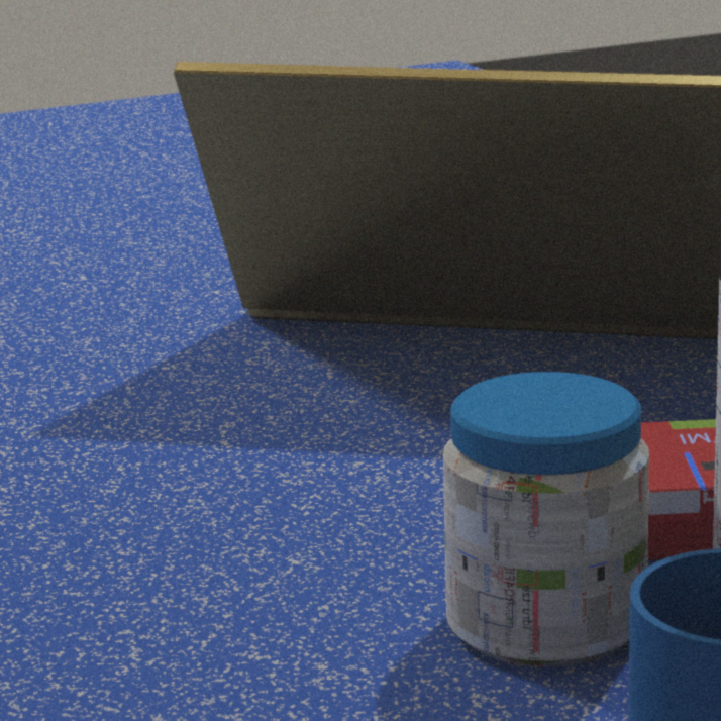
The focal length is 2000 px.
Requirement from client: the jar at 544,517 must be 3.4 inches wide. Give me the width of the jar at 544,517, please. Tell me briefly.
I'd put it at 3 inches.
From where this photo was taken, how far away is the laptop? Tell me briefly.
41.4 inches or so.
